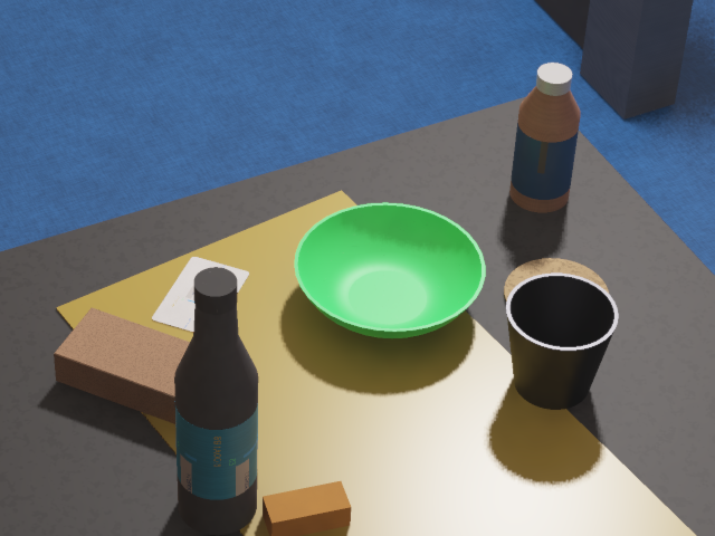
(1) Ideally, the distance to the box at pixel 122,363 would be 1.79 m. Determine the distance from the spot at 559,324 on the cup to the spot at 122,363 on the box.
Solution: roughly 0.36 m
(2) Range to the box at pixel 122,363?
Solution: roughly 1.62 m
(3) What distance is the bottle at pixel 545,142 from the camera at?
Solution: roughly 1.78 m
